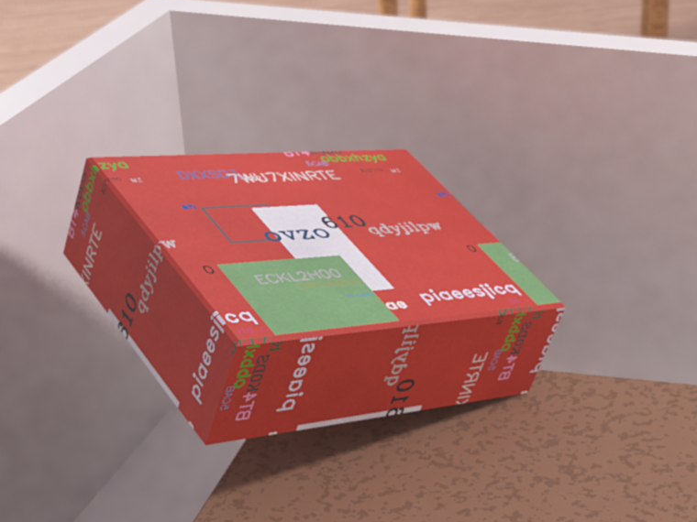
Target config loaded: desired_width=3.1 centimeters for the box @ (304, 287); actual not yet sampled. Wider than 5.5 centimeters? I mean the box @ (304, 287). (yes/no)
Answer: yes
